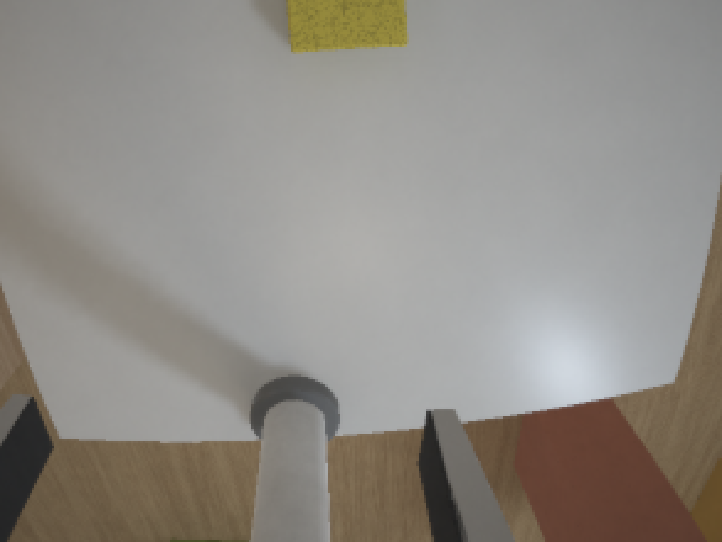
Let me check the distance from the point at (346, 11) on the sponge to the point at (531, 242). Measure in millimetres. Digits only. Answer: 263
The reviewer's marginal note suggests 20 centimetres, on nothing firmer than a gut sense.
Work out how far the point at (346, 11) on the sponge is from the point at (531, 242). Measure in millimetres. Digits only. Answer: 263
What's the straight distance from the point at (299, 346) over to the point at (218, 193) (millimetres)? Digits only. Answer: 164
